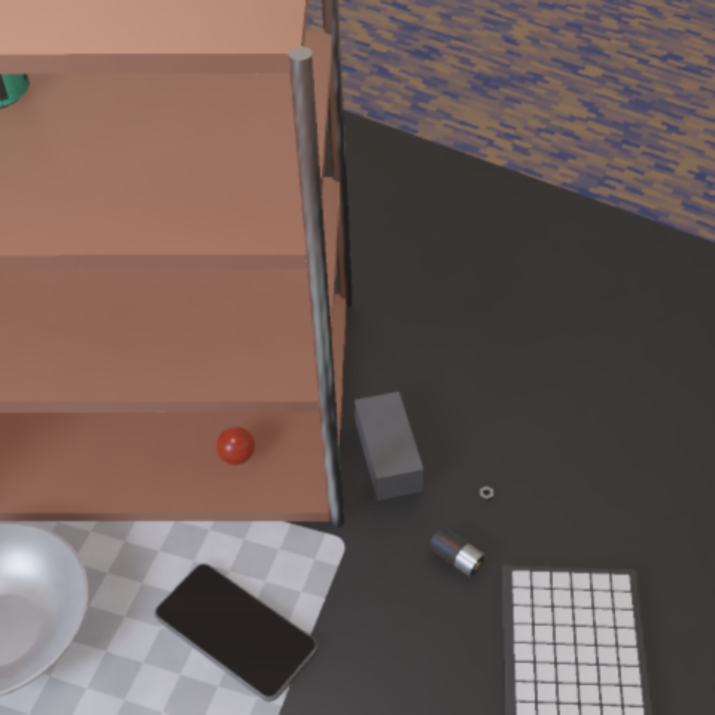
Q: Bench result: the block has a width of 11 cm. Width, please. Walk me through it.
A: Actual size = 11.0 cm (your figure)
No estimate is needed, so the answer is 11.0 cm.
